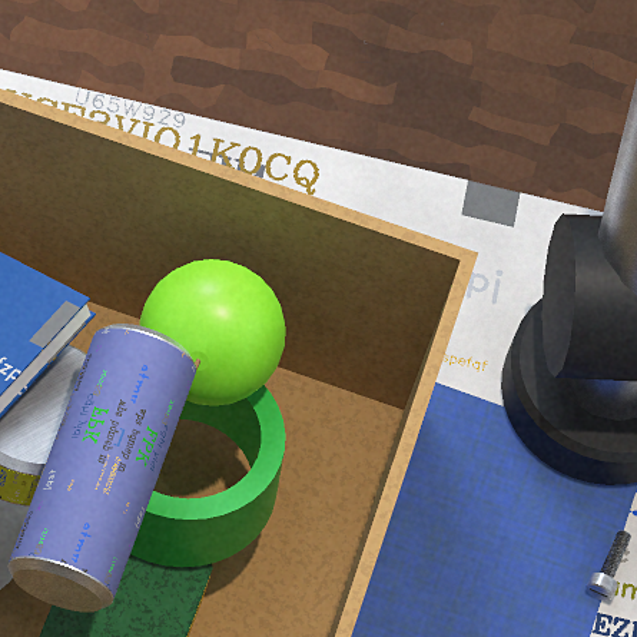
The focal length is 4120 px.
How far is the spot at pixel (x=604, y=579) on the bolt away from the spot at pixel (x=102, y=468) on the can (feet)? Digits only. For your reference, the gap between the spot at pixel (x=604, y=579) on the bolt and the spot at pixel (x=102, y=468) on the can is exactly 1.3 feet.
1.3
